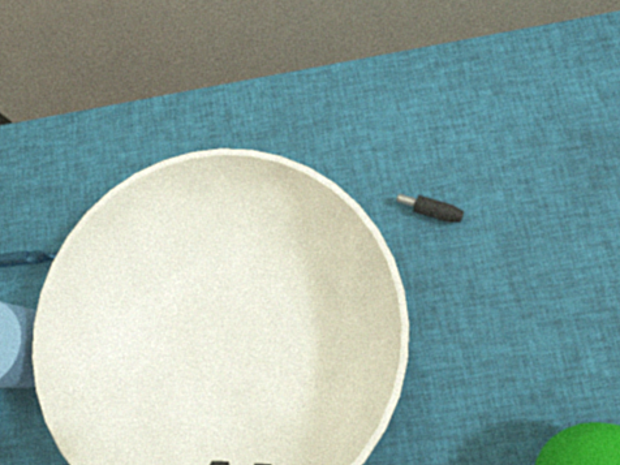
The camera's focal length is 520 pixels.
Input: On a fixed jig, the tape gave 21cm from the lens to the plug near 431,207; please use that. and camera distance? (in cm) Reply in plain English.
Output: Using the given value, 21 centimetres.
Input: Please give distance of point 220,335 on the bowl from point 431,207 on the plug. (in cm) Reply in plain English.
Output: 9.9 centimetres
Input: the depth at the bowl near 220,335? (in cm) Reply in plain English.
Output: 20.5 centimetres.
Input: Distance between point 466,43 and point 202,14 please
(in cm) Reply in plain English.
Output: 39 centimetres
